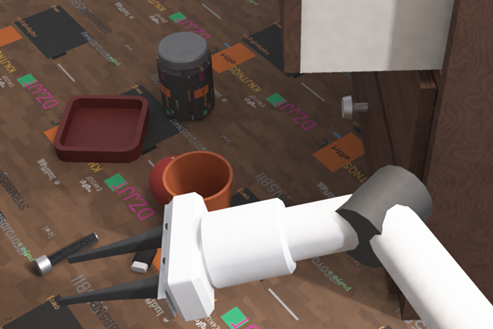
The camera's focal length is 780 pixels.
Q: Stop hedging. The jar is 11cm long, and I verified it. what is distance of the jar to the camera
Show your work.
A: Actual span: about 11.0 cm (given)
Endpoints: (181, 32), (190, 120)
Span in pixels = sqrt((190 - 181)^2 + (120 - 32)^2) = 88 px
Depth = focal length * actual span / span in pixels = 780 * 11.0 / 88 = 97.5 cm
